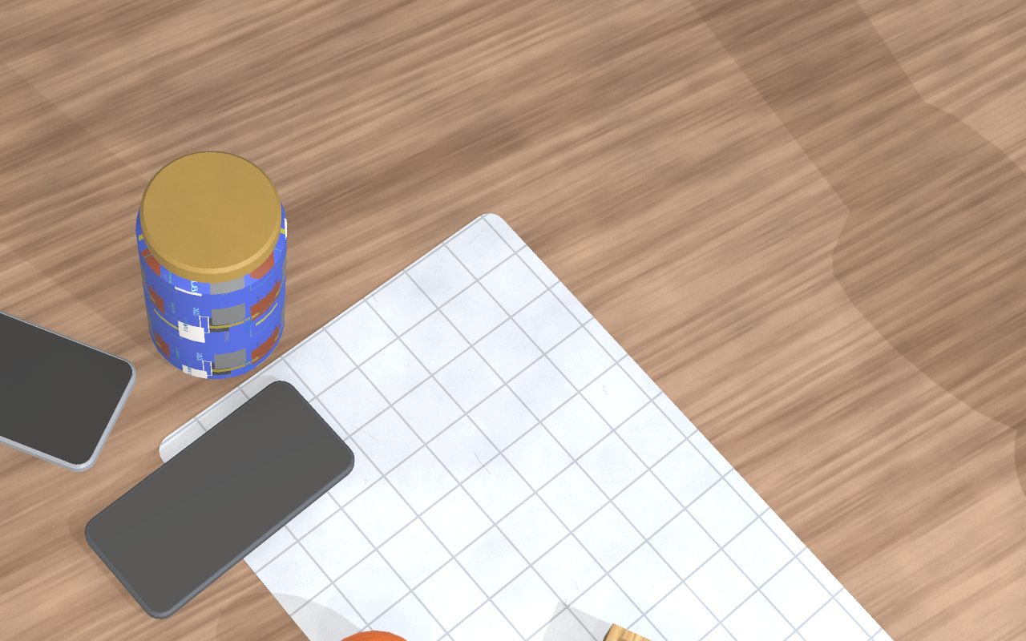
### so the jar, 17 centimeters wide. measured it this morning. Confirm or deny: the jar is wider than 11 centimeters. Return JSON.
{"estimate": true}

